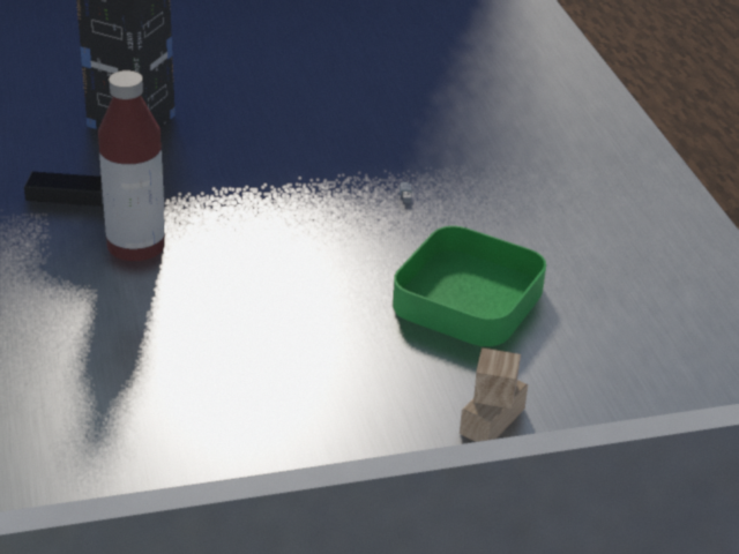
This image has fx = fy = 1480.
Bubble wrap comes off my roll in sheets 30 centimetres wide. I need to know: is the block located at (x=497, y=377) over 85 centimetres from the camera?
yes
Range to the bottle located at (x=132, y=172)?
around 139 centimetres
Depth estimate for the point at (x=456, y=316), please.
around 136 centimetres
